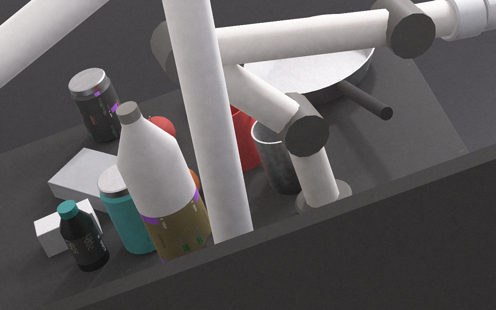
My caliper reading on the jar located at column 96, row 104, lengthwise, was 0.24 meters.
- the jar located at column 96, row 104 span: 0.24 meters
